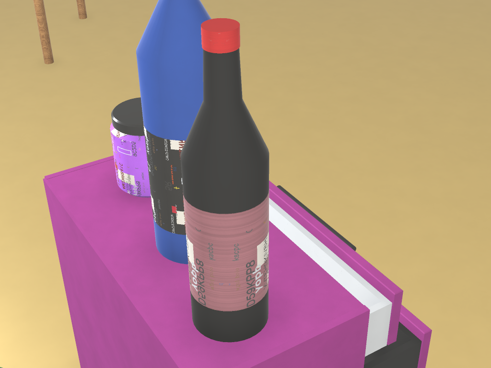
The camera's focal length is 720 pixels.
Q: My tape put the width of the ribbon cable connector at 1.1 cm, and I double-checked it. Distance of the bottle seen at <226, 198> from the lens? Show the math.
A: Real size ≈ 7.3 cm
Edges: (182, 180), (268, 180)
Apparent size = 268 - 182 = 86 px
Depth = focal length * real size / apparent size = 720 * 7.3 / 86 = 61.1 cm
